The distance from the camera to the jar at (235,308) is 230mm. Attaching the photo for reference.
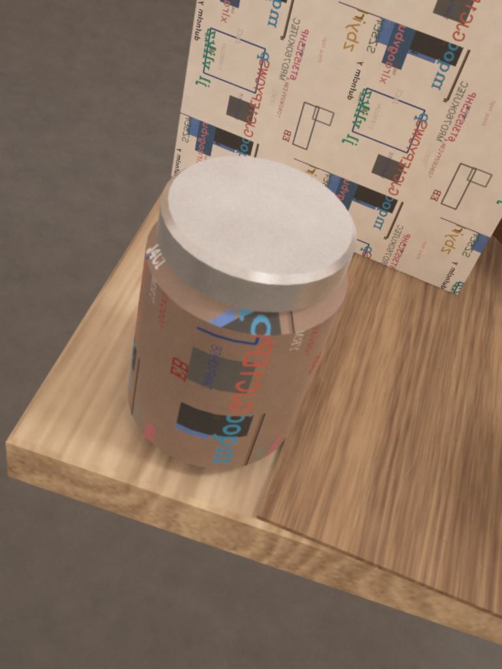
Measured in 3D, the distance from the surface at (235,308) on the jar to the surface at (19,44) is 2545mm.
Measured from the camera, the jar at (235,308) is 230mm away.
